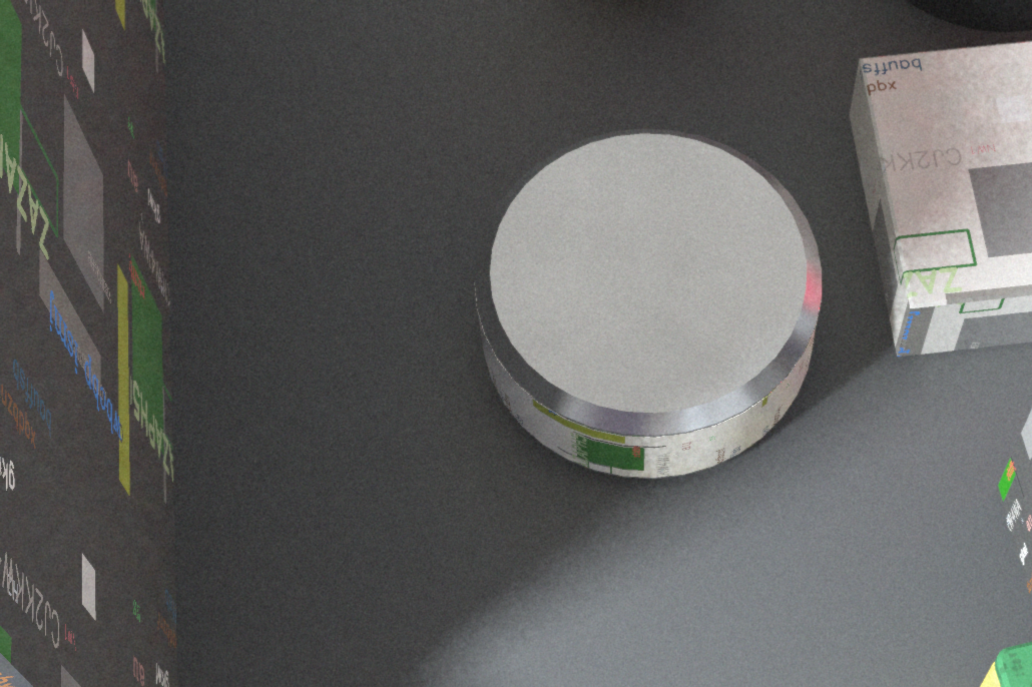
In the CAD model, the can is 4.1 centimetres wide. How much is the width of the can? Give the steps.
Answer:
Actual span ≈ 4.1 cm (given)
Answer: 4.1 cm
